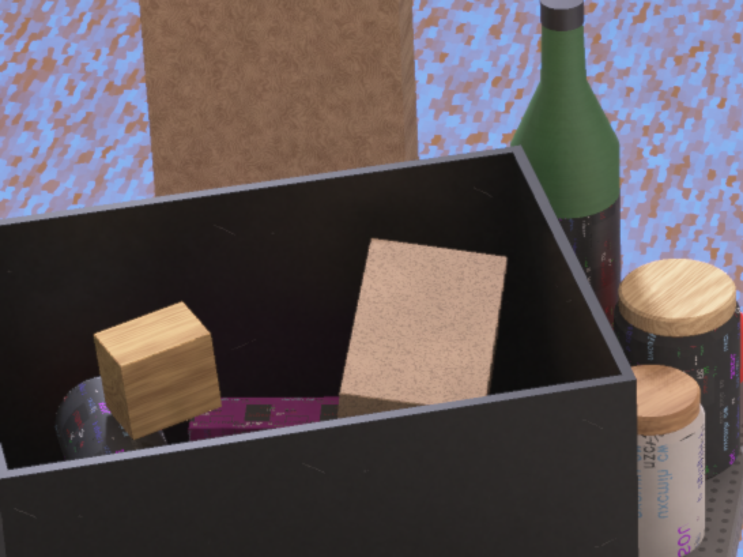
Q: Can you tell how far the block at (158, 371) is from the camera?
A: Looks like 2.76 meters.
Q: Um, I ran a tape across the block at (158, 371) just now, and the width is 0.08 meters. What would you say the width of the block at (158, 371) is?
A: The answer is 0.08 meters.
